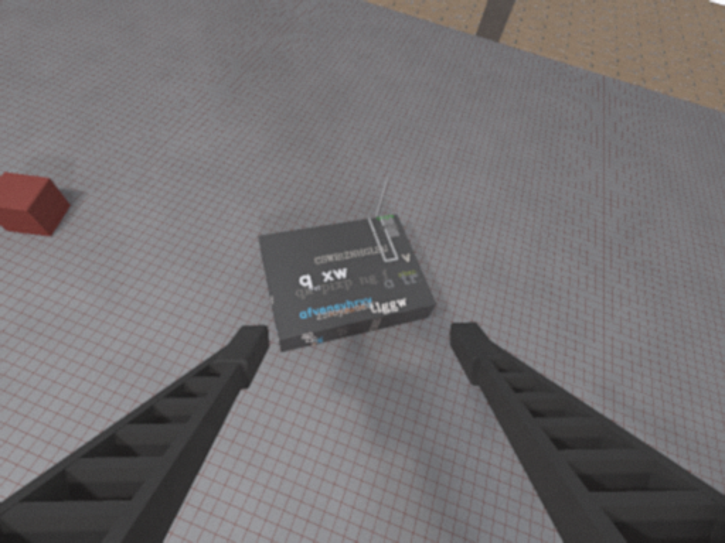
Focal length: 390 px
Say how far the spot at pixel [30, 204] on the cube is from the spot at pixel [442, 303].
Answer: 42.4 centimetres.
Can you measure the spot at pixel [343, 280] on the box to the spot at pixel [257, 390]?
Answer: 13 centimetres.
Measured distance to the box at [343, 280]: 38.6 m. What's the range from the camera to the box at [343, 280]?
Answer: About 38.6 centimetres, going by the photo. Is 38.6 m a typo?
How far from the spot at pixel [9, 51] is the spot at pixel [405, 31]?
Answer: 62.8 centimetres.
